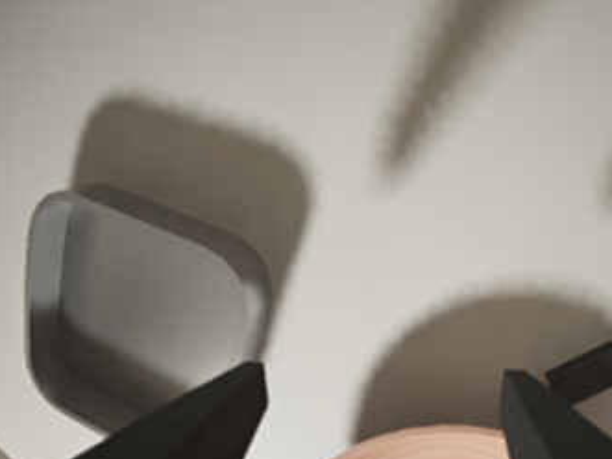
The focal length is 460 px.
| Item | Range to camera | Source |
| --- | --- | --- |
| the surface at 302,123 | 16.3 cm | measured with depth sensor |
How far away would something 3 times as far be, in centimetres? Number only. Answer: 48.9
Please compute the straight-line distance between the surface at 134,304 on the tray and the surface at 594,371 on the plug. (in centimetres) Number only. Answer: 19.1
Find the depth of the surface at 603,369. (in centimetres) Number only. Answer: 13.7
